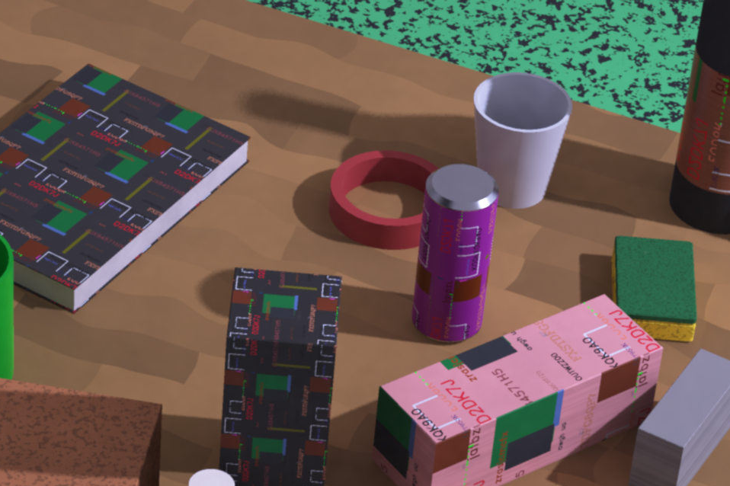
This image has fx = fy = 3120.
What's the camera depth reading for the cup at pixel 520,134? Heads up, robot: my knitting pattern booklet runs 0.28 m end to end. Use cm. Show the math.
Real size ≈ 10.6 cm
Endpoints: (523, 72), (523, 207)
Apparent size = 207 − 72 = 135 px
Depth = focal length × real size / apparent size = 3120 × 10.6 / 135 = 245.0 cm
